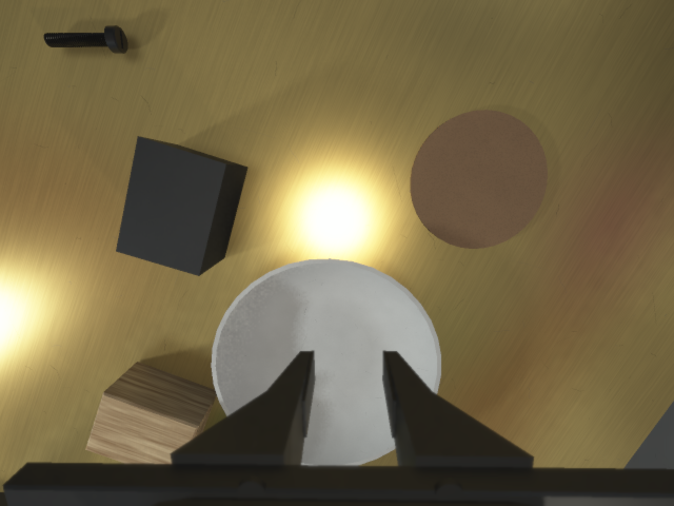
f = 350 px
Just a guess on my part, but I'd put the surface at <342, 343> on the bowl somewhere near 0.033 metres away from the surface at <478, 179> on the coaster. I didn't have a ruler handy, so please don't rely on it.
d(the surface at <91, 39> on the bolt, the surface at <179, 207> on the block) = 0.124 metres.
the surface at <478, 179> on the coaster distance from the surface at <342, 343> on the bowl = 0.152 metres.
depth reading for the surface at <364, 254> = 0.258 metres.
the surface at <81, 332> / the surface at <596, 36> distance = 0.416 metres.
